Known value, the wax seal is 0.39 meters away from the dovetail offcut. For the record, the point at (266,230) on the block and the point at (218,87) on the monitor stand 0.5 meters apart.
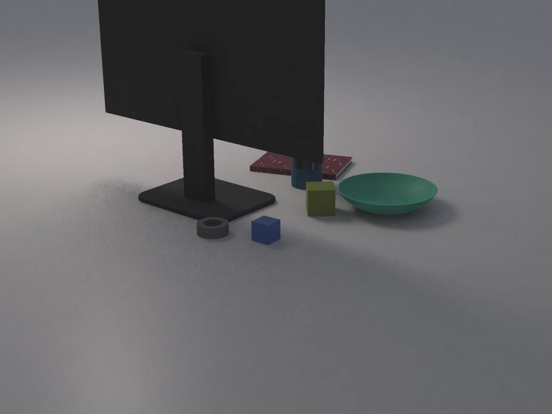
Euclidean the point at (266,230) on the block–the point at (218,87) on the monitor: 0.5 meters
